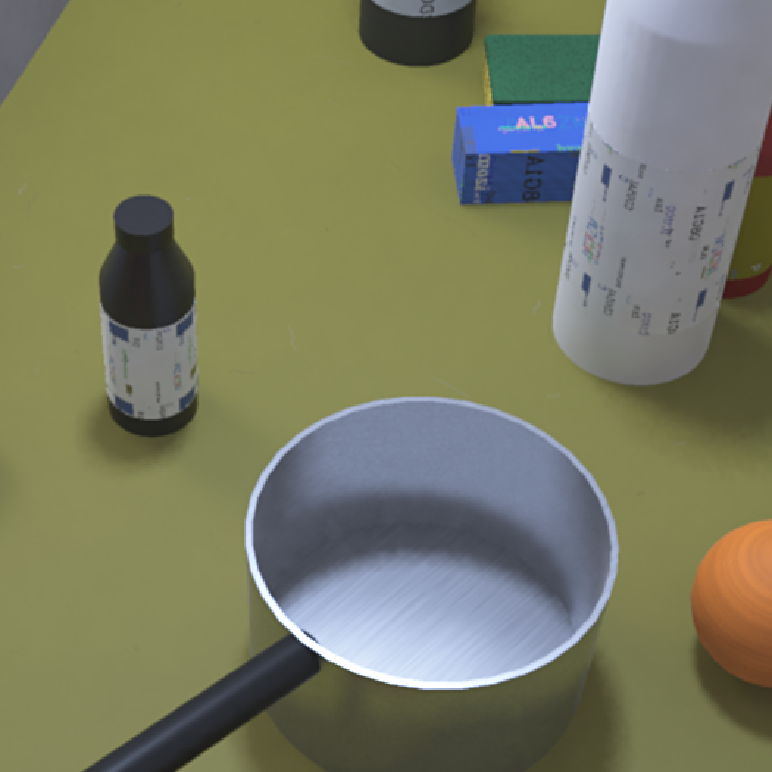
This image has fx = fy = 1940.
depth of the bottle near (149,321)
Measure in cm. 99.2
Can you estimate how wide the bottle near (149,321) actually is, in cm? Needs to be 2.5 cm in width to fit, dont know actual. 4.8
